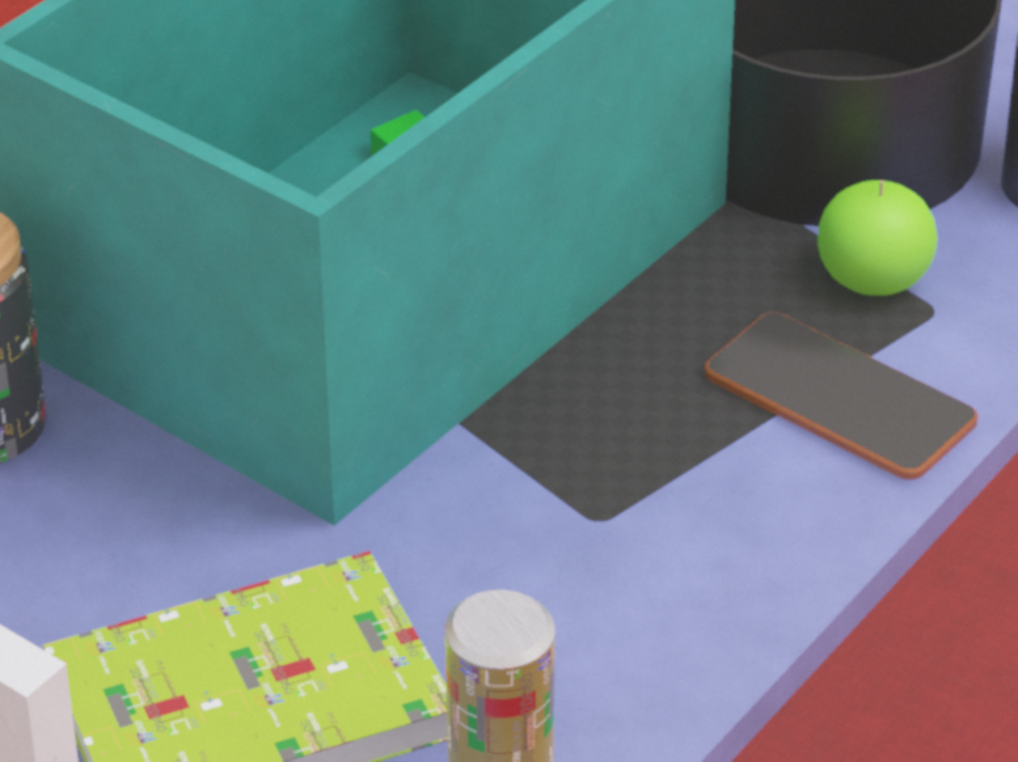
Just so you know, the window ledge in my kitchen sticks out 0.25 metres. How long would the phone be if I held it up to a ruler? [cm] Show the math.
Depth ≈ 183.6 cm
Edge pixels: (733, 340), (950, 449)
Size in pixels = √((950 − 733)² + (449 − 340)²) = 243 px
Focal length ≈ 3160 px
True size = depth × size in pixels / focal length = 183.6 × 243 / 3160 = 14.1 cm
